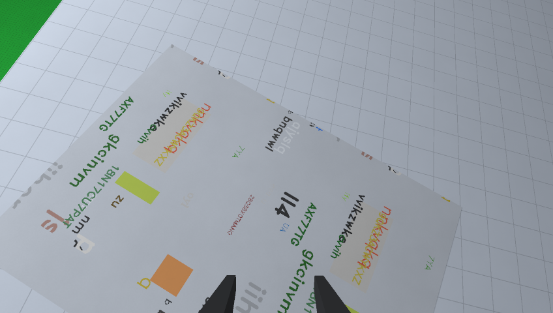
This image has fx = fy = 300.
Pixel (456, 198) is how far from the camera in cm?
Pixel (456, 198) is at a depth of 26cm.
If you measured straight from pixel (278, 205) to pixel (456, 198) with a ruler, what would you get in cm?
Going straight from pixel (278, 205) to pixel (456, 198) covers 15.7cm.
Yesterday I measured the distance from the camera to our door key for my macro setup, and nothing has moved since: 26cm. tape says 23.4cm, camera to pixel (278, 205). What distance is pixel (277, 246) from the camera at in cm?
Pixel (277, 246) sits 22.2cm from the camera.
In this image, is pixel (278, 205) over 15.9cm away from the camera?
Yes.
